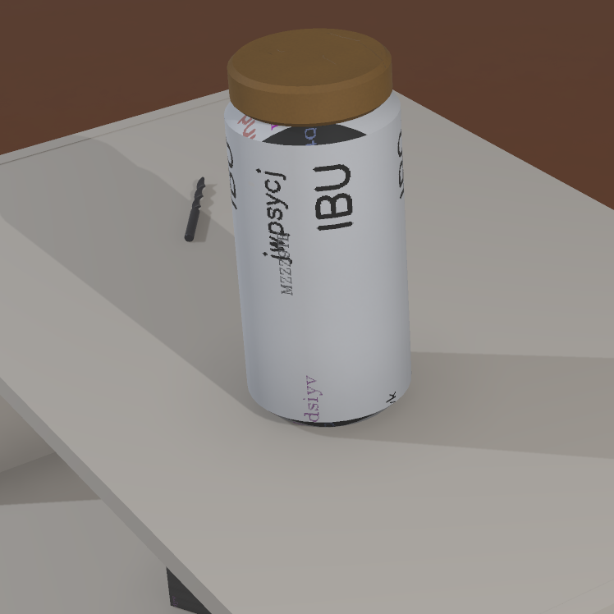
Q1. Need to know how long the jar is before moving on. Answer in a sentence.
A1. It's 14.5cm long.

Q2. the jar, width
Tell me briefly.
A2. 6.1cm

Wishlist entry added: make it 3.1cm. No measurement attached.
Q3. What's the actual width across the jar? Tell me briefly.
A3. Just about 6.1cm.

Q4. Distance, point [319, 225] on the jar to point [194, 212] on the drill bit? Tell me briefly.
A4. Roughly 21.1cm.

